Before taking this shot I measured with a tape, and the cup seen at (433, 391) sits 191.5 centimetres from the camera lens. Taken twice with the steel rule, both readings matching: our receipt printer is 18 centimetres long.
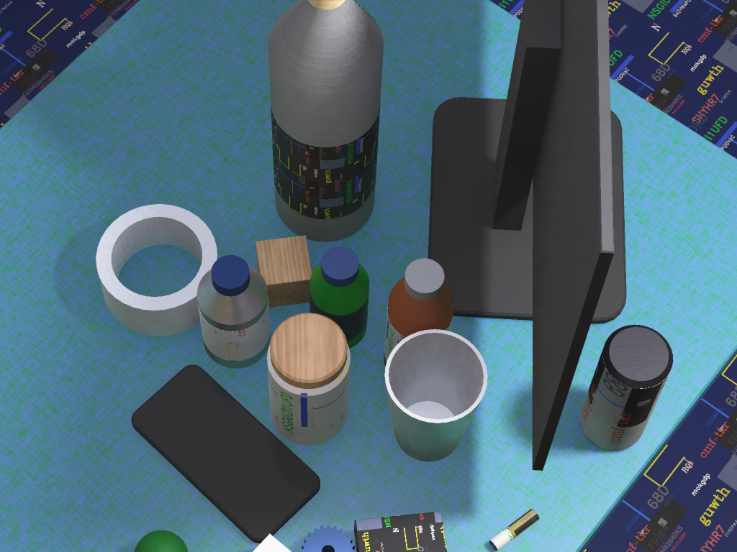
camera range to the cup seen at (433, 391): 191.5 centimetres
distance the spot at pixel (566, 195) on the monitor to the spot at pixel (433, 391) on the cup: 39.3 centimetres
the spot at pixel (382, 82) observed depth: 214.6 centimetres
